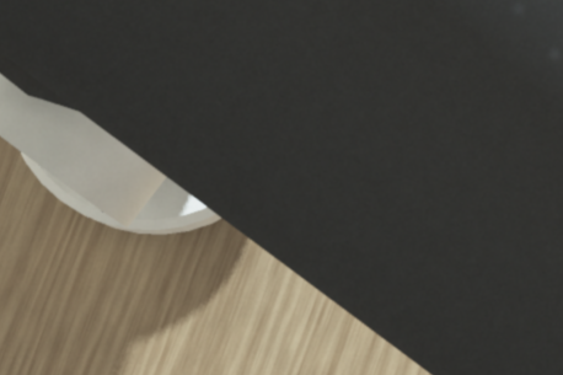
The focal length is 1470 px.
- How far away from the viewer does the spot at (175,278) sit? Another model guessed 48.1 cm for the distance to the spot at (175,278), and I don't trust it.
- About 64 cm.
